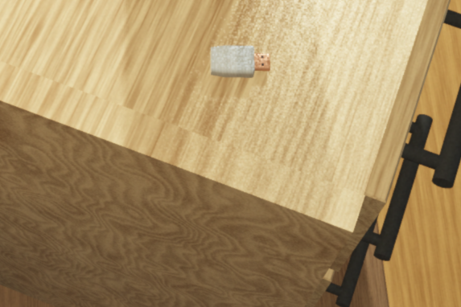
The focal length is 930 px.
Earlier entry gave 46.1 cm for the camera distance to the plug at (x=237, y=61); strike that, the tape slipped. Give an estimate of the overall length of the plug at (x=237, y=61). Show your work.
Distance from the camera: about 39.7 cm
Opposite edges: (211, 61), (269, 61)
Size in the image = 269 - 211 = 58 px
Actual size = distance from the camera * size in the image / focal length = 39.7 * 58 / 930 = 2.5 cm
